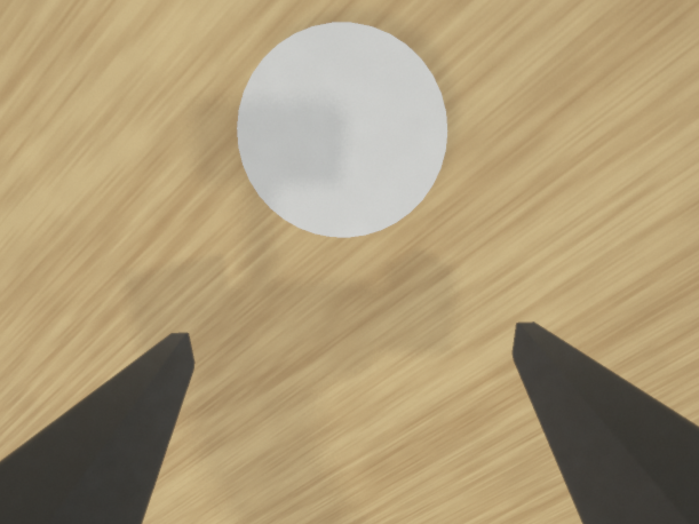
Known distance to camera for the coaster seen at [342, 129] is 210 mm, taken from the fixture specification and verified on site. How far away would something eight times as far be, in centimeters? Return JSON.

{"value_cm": 168}

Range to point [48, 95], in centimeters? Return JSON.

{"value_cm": 21.2}

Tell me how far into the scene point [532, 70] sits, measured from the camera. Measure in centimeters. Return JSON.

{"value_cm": 20.2}

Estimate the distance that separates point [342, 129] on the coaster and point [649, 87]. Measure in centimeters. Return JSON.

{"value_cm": 12.8}

